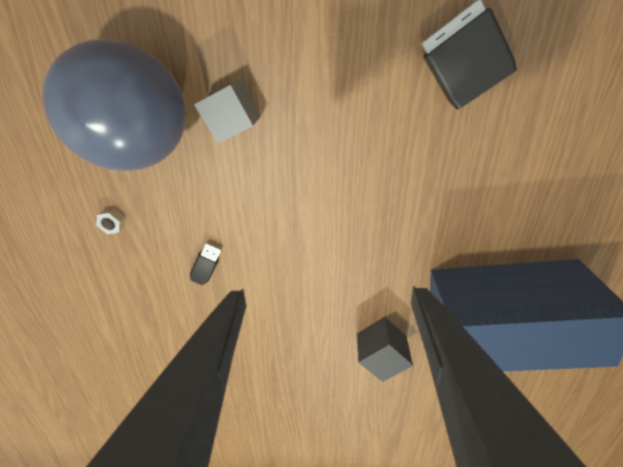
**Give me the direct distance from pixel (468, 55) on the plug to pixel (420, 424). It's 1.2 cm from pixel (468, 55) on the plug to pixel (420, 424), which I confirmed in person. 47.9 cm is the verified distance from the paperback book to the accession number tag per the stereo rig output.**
About 34.8 cm, going by the photo. Is 1.2 cm a typo?

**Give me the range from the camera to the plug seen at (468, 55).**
approximately 18.8 cm

